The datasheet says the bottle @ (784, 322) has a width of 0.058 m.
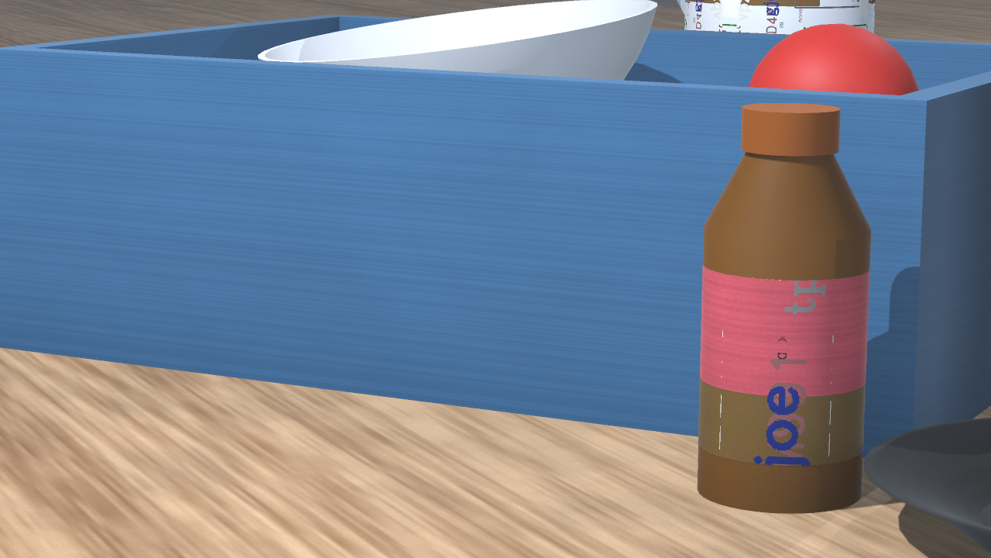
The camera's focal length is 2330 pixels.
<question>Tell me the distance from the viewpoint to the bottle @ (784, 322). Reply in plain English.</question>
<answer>The depth is 0.802 m.</answer>
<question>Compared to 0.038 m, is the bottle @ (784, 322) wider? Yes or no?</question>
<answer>Yes.</answer>
